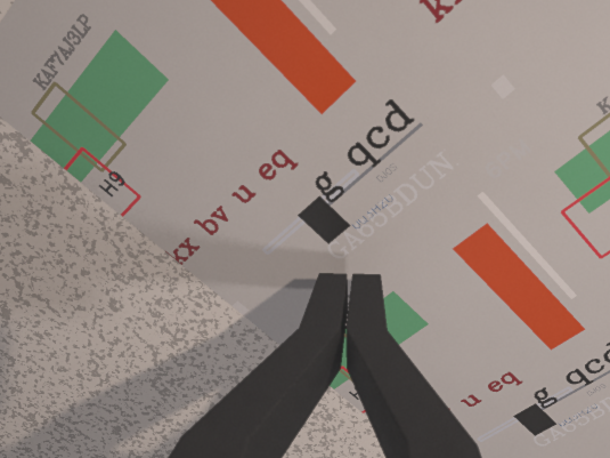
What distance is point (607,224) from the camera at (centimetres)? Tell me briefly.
15.3 cm from the camera.
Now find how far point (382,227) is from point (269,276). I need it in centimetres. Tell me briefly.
4.3 cm or so.
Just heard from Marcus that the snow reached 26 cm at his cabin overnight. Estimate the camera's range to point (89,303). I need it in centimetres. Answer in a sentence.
I'd estimate 20 cm.
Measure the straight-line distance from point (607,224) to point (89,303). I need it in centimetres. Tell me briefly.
17.9 cm
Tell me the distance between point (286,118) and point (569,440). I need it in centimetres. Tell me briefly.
16.3 cm
